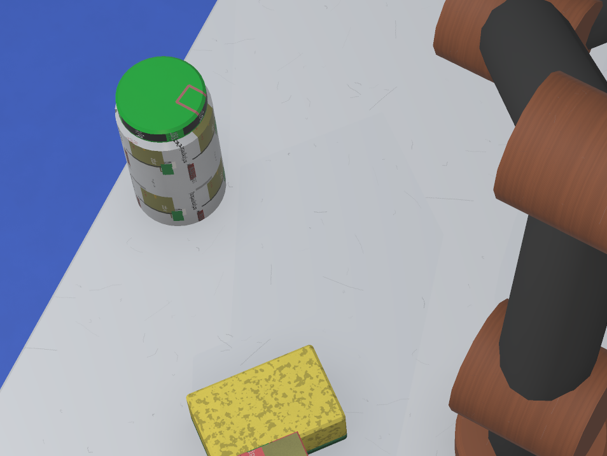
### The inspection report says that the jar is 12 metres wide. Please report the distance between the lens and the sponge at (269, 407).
Approx. 1.44 metres.

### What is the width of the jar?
12 metres can't be right. It looks like about 0.06 metres.

